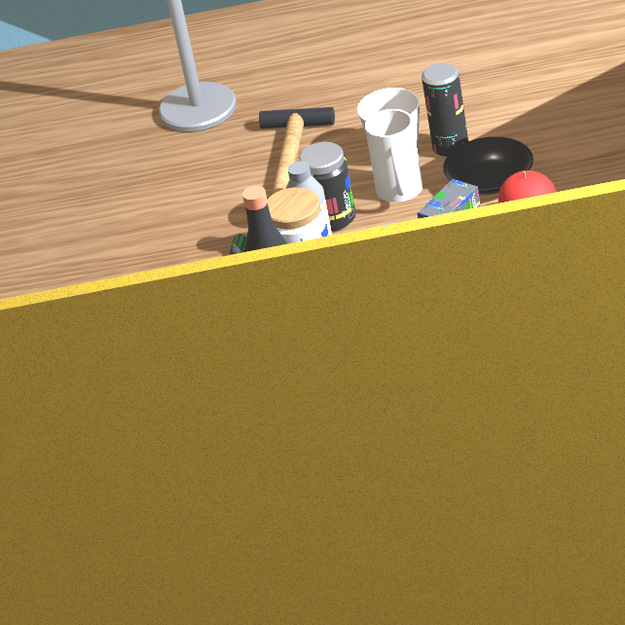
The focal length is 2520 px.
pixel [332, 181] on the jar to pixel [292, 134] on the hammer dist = 0.24 metres.
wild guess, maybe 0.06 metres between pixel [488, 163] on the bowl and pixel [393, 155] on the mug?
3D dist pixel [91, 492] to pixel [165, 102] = 0.96 metres.
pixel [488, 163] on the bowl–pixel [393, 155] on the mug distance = 0.18 metres.
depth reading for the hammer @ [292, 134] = 3.69 metres.
